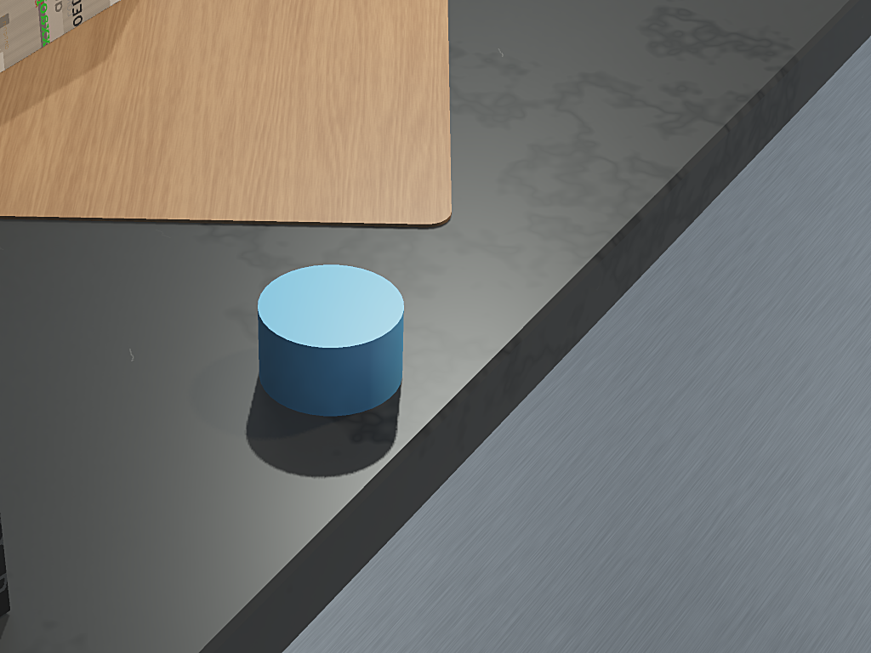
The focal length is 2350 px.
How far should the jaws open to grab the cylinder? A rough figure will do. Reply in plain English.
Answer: It's about 4 cm across.
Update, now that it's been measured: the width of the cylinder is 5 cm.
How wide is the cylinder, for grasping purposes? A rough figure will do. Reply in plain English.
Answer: Based on your figure, 5 cm.
